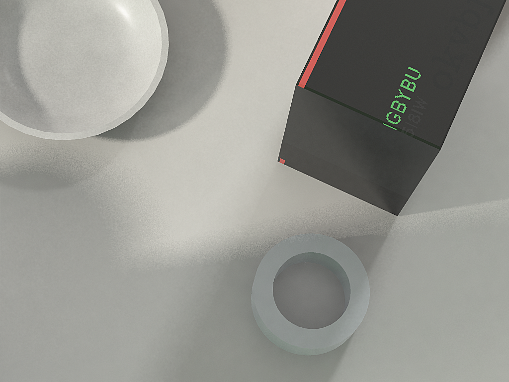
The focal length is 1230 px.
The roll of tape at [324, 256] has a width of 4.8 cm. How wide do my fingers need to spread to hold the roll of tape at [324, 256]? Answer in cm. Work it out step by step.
Physical size = 4.8 cm, as given
Answer: 4.8 cm
